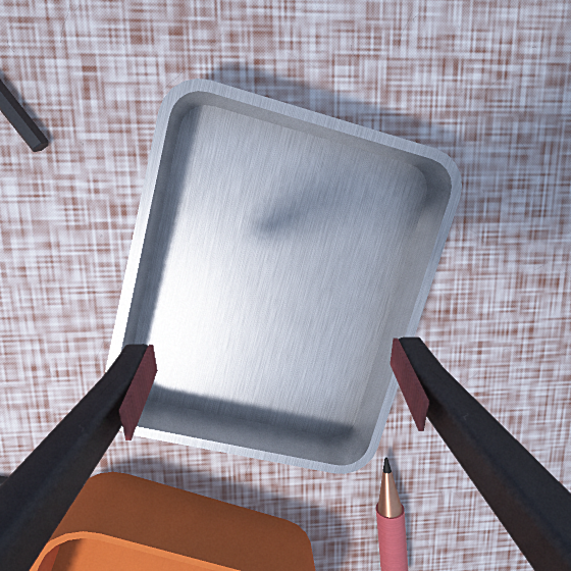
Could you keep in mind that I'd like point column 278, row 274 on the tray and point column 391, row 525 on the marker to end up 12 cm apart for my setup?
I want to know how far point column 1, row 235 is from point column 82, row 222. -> 4.2 cm
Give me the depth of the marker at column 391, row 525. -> 26 cm
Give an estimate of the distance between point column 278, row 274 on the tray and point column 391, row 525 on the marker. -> 16.8 cm
